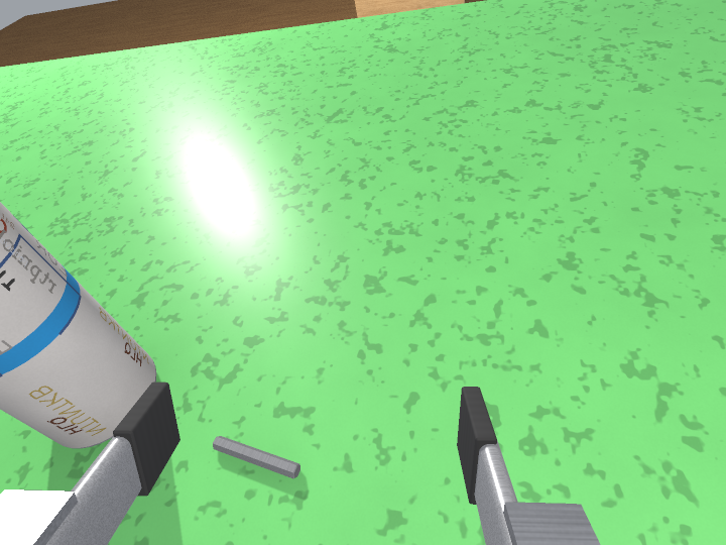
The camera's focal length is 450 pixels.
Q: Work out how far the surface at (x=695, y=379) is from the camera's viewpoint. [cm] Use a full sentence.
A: In camera coordinates, the surface at (x=695, y=379) has a depth of 17.8 centimeters.
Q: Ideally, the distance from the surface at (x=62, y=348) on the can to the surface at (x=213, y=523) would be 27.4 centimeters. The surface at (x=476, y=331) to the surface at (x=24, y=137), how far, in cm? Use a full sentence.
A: Measured point to point, the surface at (x=476, y=331) and the surface at (x=24, y=137) are 50.2 centimeters apart.
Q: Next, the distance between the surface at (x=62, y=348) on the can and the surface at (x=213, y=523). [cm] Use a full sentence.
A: The 3D distance between the surface at (x=62, y=348) on the can and the surface at (x=213, y=523) comes to 8.8 centimeters.
